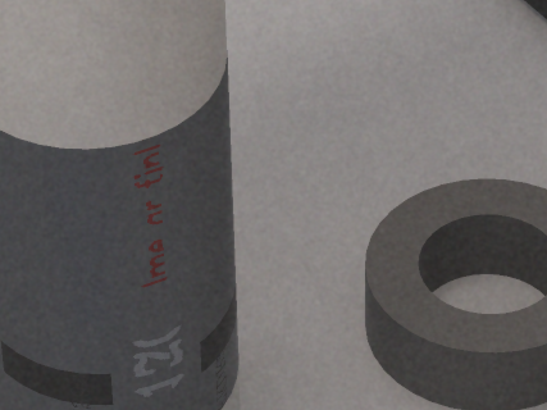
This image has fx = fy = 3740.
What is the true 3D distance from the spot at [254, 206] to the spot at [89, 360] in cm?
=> 10.9 cm
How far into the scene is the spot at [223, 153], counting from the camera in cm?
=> 76.8 cm
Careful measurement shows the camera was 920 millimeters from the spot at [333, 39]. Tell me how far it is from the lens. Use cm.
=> 92 cm
